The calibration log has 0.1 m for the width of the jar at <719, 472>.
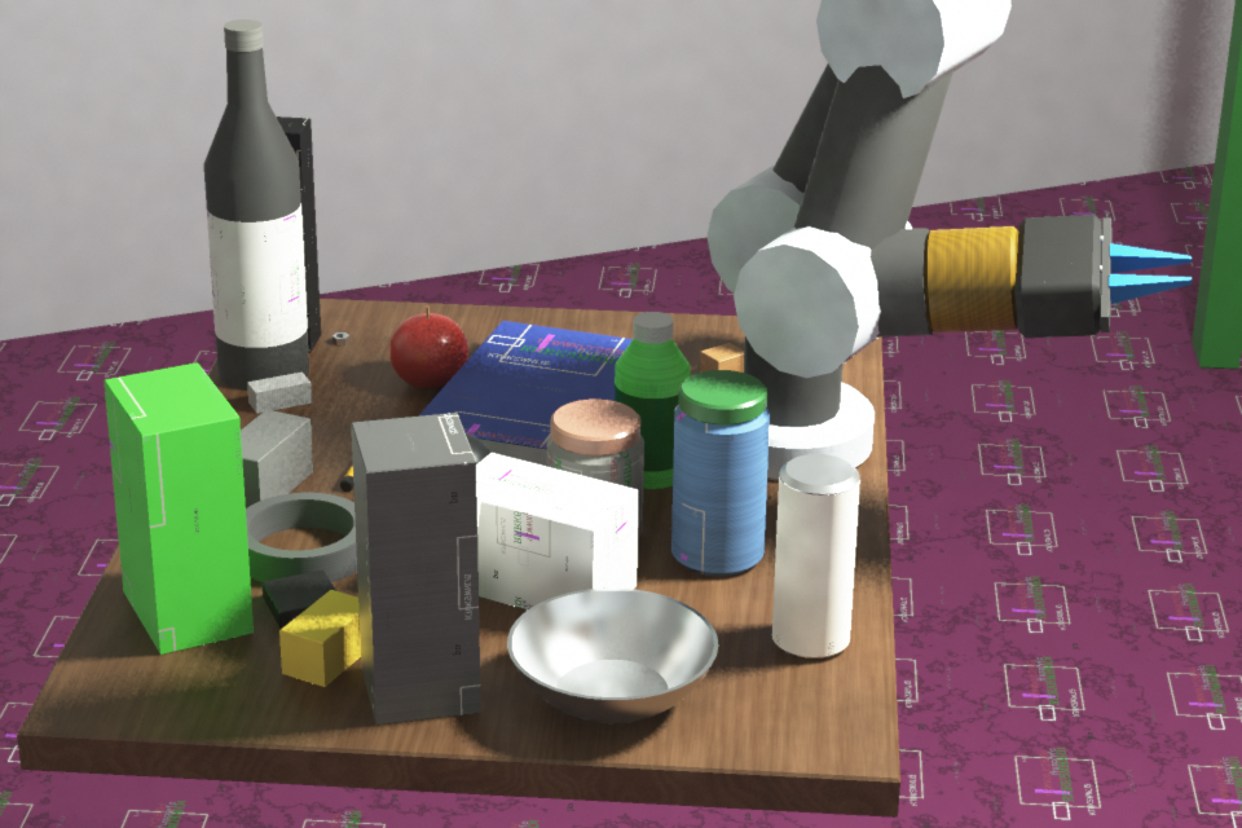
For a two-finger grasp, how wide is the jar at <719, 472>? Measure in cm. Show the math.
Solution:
True size ~ 10.0 cm (as stated)
Answer: 10.0 cm
